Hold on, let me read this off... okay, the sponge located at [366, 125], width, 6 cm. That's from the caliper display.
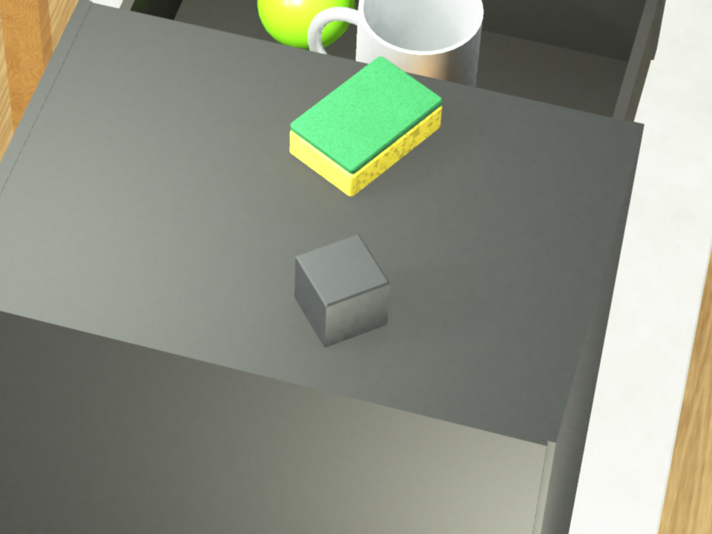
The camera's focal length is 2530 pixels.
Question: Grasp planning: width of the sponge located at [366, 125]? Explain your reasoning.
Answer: True size = 6.0 cm (from the question)
Answer: 6.0 cm
